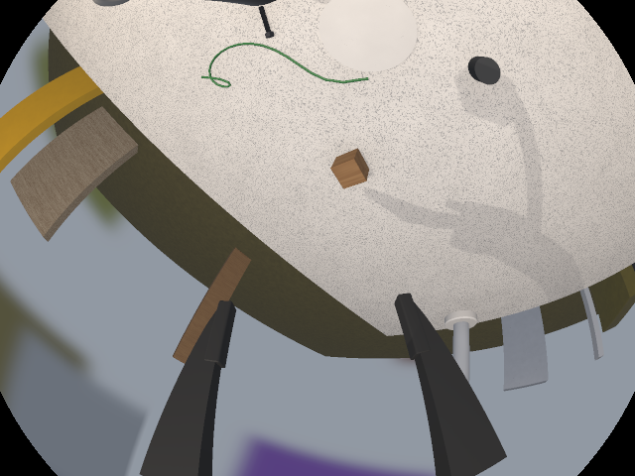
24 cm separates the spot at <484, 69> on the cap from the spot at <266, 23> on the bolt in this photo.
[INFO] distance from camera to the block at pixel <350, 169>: 25.7 cm.
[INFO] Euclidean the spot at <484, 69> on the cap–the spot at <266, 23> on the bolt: 24 cm.
